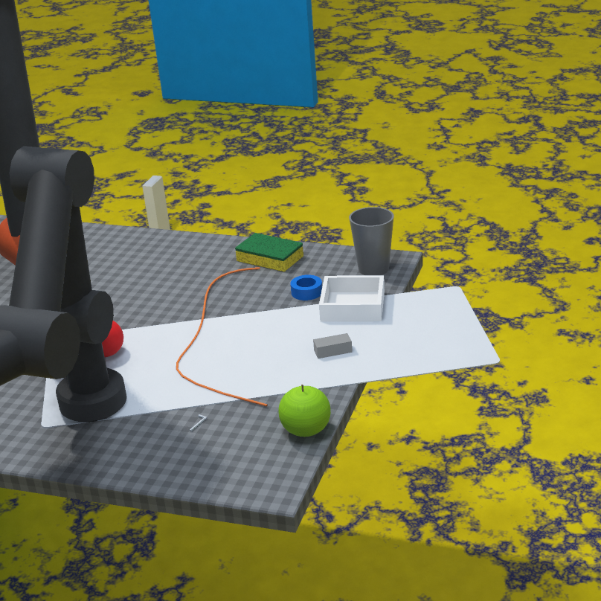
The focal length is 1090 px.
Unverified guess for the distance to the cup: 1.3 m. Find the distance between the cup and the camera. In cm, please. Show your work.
True size ≈ 6.3 cm
Edge pixels: (353, 242), (391, 240)
Size in the image = sqrt((391 - 353)^2 + (242 - 240)^2) = 38 px
Distance = focal length * true size / size in the image = 1090 * 6.3 / 38 = 180.7 cm
